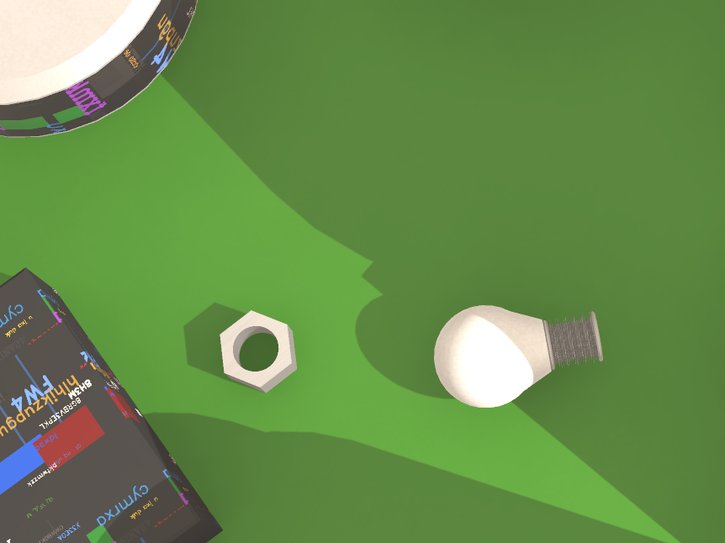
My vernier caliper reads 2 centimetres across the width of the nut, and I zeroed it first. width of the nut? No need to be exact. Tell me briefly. Edge to edge, the nut spans 2 centimetres.
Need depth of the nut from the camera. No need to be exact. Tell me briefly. Relative to the camera, the nut sits at a depth of 51 centimetres.
